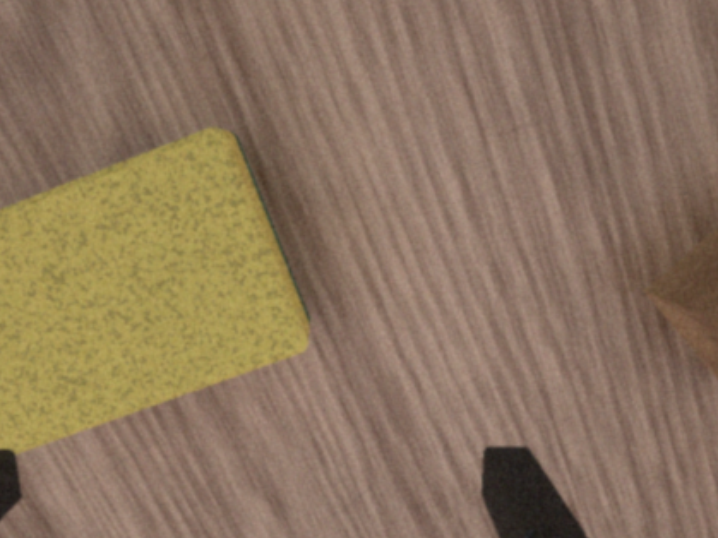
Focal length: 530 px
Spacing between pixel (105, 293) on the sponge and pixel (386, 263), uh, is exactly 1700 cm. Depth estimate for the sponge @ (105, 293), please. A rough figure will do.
14 cm.
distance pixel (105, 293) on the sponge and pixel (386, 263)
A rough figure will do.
That 1700 cm doesn't fit this picture. I'd estimate 8 cm.
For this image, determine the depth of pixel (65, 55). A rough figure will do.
15 cm.
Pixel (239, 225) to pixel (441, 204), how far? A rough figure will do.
6 cm.
